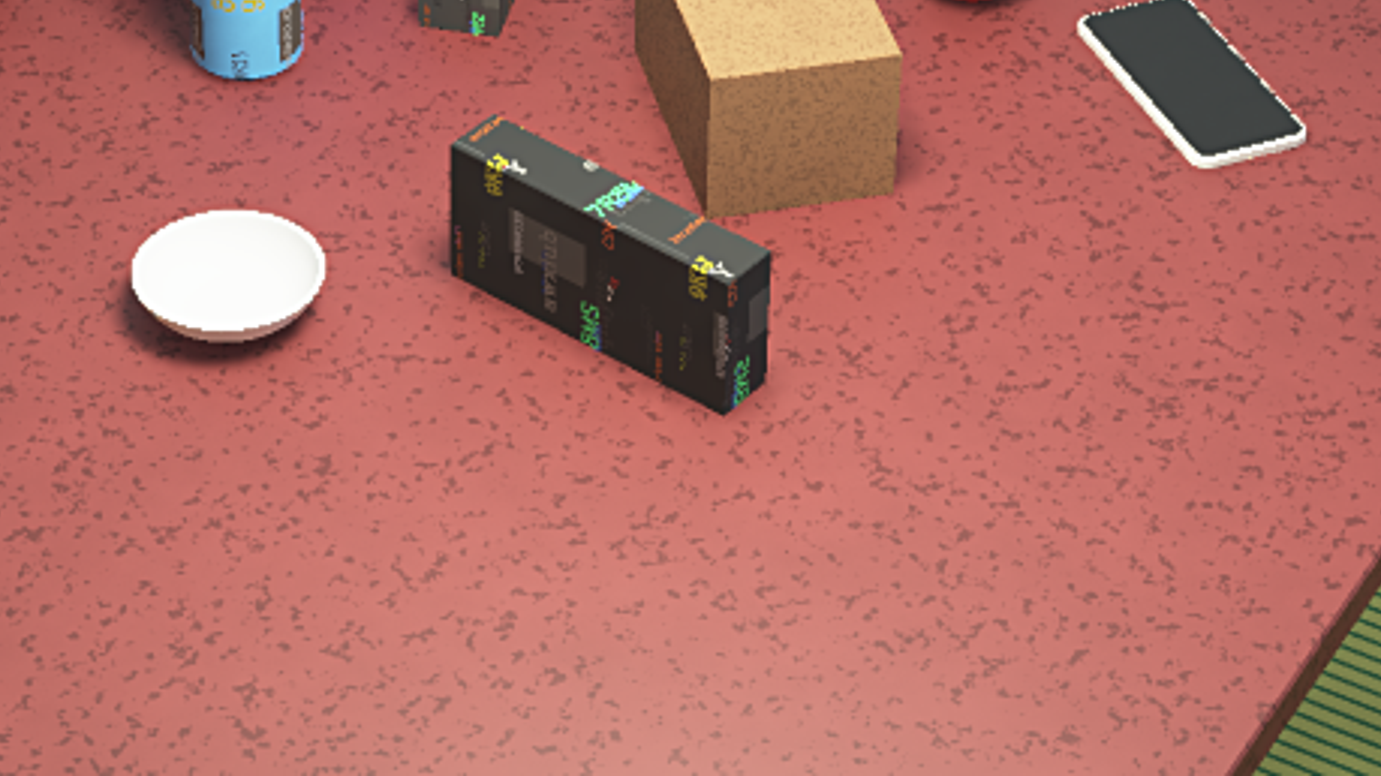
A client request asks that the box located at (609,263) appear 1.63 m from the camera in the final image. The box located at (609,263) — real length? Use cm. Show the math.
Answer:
Distance from the camera: about 225.1 cm
Edge pixels: (449, 179), (766, 344)
Size in pixels = sqrt((766 - 449)^2 + (344 - 179)^2) = 357 px
Focal length: about 4330 px
Actual size = distance from the camera * size in pixels / focal length = 225.1 * 357 / 4330 = 18.6 cm
